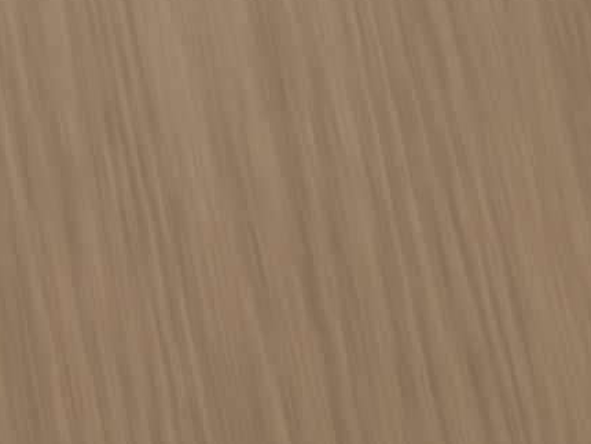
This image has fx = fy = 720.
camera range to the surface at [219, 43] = 26 cm
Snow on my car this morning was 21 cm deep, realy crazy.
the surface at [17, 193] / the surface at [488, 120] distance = 17 cm
